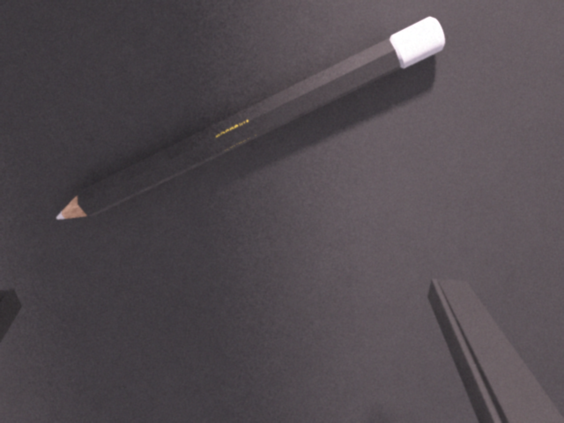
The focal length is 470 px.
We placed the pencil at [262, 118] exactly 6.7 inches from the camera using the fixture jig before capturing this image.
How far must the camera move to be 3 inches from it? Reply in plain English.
It works out to 3.7 inches.

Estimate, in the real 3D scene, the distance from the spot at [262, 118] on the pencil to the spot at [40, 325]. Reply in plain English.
Straight line: 6.2 inches.

